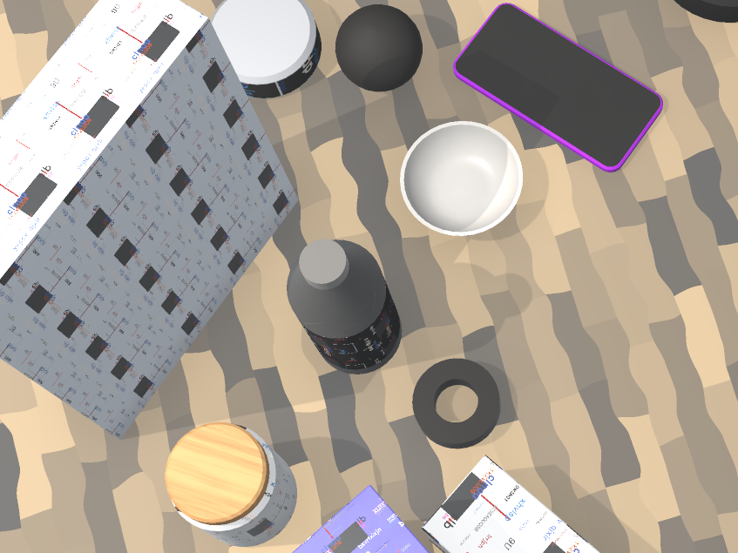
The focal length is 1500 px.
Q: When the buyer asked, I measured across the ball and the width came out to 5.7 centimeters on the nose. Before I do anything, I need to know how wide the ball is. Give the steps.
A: Actual size ≈ 5.7 cm (from the question)
No estimate is needed, so the answer is 5.7 cm.
